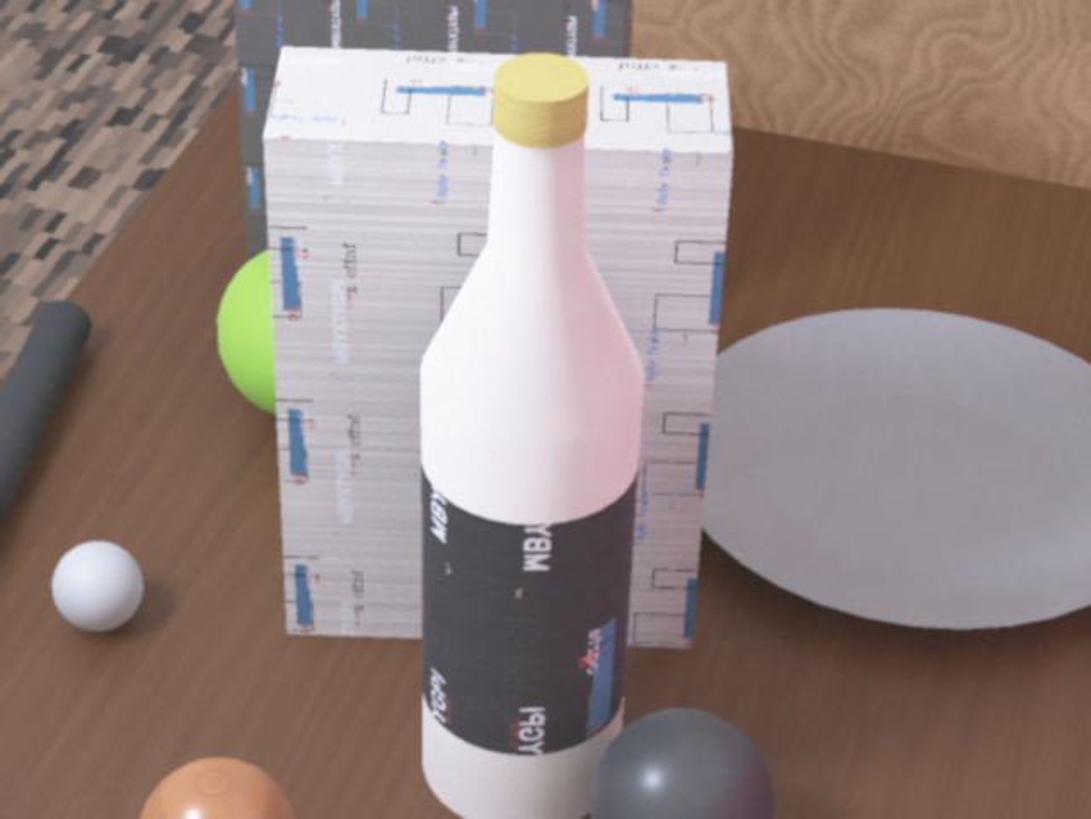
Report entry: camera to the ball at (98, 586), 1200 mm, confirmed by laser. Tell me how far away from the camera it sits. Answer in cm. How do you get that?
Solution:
Distance from the camera = 120.0 cm (your figure)
Answer: 120.0 cm
